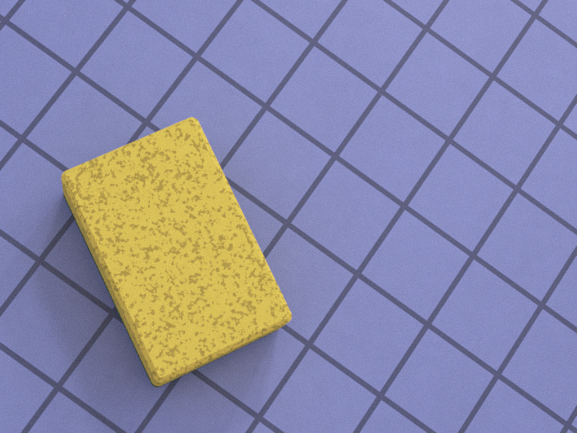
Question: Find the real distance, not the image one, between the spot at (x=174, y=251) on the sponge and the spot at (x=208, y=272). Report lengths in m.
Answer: approx. 0.017 metres

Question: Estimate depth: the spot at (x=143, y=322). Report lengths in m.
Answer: approx. 0.518 metres

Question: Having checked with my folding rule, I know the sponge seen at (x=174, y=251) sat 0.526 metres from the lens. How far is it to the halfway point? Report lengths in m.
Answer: 0.263 metres

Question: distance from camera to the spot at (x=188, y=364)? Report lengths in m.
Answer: approx. 0.517 metres

